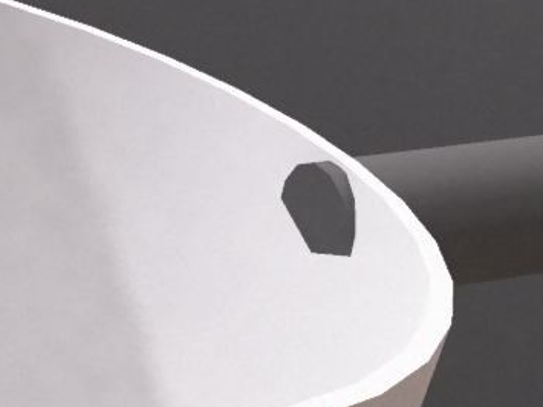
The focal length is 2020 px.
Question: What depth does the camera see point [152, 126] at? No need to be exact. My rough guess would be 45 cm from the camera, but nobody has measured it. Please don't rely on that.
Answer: Roughly 33 cm.

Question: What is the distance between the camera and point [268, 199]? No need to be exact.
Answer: I'd say 31 cm.

